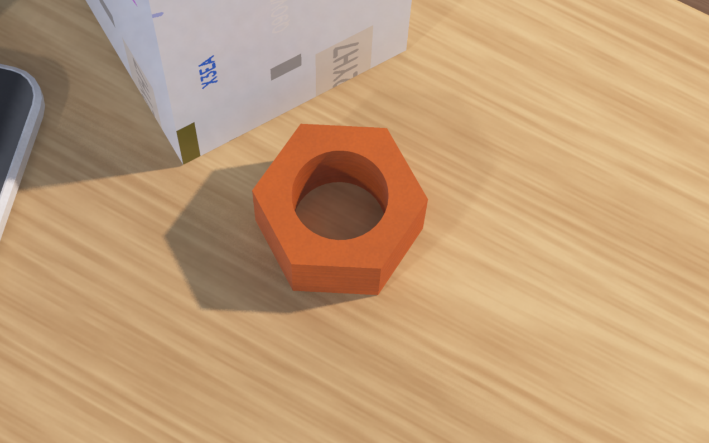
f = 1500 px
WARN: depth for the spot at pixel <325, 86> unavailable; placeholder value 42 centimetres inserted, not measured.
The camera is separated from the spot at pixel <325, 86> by 41 centimetres.
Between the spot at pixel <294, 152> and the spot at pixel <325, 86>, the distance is 3 centimetres.
